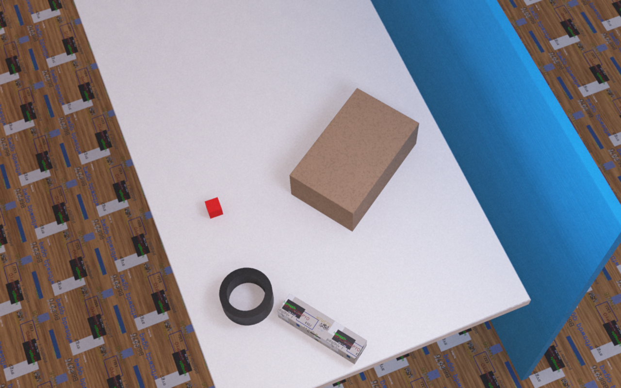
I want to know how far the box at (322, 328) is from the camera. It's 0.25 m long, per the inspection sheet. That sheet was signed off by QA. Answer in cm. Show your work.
Physical size: about 25.0 cm (from the question)
Edges: (282, 303), (361, 352)
Size in the image = sqrt((361 - 282)^2 + (352 - 303)^2) = 93 px
Focal length: about 960 px
Distance from the camera = focal length * physical size / size in the image = 960 * 25.0 / 93 = 258.1 cm
